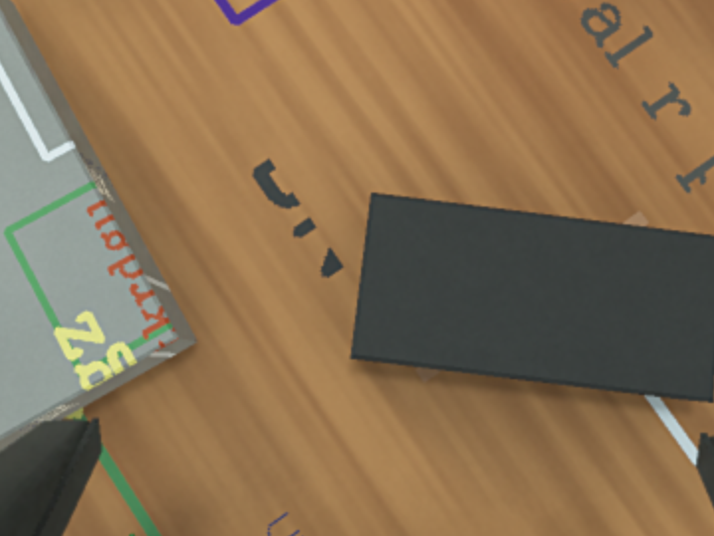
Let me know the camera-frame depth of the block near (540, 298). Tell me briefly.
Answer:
Its depth is about 217 millimetres.
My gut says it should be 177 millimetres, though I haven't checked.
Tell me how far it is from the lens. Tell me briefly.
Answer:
The camera is 217 millimetres from the block near (540, 298).
